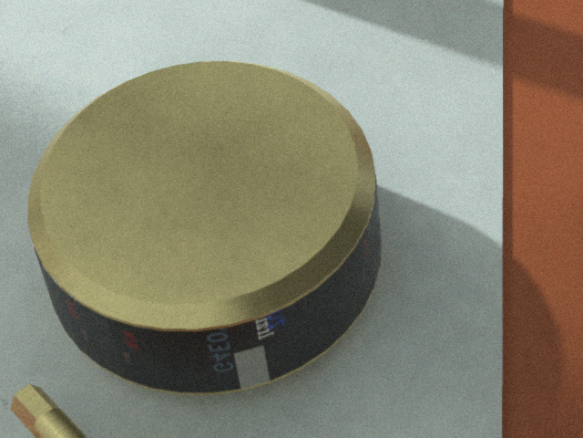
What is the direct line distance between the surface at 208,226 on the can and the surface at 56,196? I'd say 3.9cm.
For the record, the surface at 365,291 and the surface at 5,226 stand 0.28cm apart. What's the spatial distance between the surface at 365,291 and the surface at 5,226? That 0.28cm doesn't fit this picture. I'd estimate 10.2cm.
